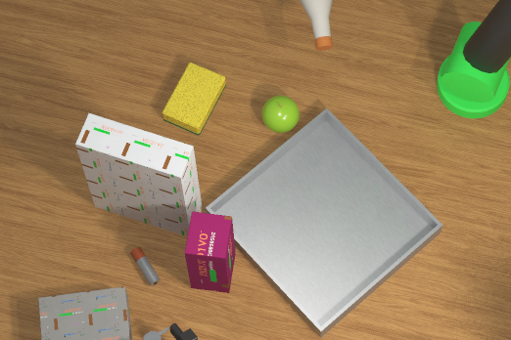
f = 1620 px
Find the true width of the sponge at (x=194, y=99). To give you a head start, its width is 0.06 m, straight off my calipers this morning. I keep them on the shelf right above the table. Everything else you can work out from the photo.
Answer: 0.06 m
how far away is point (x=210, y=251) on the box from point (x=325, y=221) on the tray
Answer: 0.23 m
